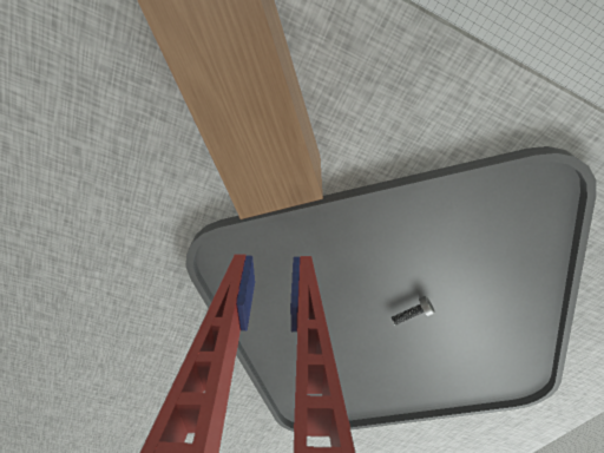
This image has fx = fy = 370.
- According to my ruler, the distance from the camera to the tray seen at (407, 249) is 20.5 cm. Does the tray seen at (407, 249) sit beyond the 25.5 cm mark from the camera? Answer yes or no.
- no
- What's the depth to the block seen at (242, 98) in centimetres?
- approximately 12.3 cm
